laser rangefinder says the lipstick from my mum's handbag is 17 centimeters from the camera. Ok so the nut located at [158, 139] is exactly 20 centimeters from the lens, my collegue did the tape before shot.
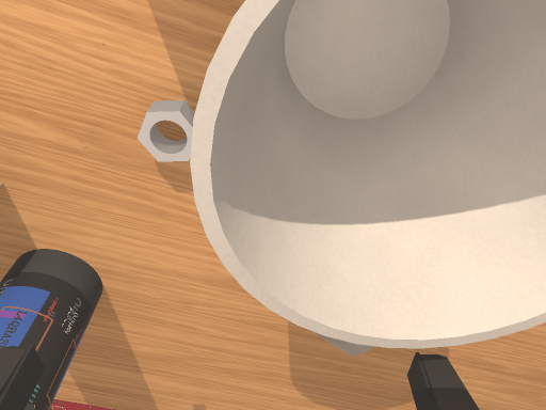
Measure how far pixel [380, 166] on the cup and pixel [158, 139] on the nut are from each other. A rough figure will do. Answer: ~11 centimeters.
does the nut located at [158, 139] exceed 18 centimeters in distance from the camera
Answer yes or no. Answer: Yes.
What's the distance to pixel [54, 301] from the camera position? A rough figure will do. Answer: ~23 centimeters.
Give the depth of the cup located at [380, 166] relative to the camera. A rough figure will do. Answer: ~17 centimeters.
